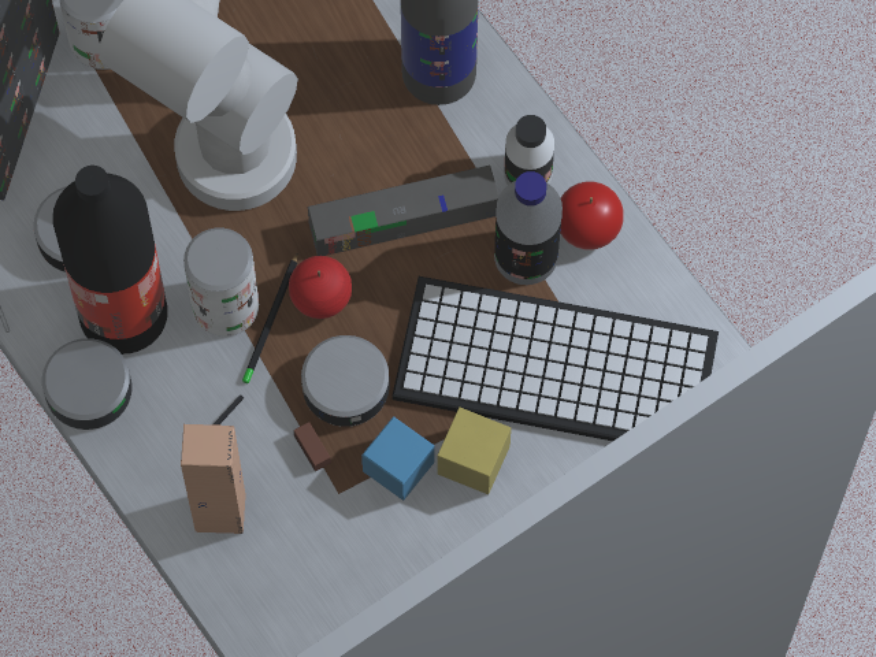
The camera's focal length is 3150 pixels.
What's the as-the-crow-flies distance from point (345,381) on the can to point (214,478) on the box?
Roughly 0.22 m.
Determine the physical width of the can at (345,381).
Something like 0.08 m.
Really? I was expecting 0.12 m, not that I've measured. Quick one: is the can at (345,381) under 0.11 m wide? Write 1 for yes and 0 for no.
1
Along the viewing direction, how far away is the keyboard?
The depth is 3.08 m.
